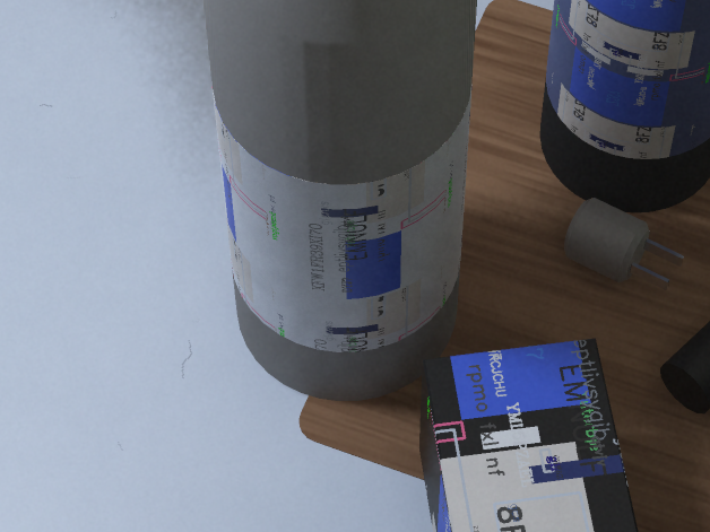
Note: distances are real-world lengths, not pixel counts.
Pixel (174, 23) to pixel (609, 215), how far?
21.5 centimeters
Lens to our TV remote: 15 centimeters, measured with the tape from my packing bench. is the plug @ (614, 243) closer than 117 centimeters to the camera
yes
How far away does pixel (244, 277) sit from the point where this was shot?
81.1 centimeters
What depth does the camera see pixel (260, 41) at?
66.3 centimeters
